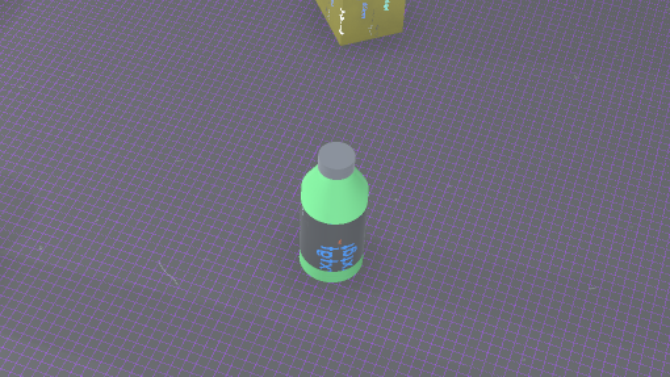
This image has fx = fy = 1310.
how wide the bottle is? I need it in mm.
53 mm
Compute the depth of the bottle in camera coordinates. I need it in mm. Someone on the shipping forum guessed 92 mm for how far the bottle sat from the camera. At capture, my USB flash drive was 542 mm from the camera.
1062 mm
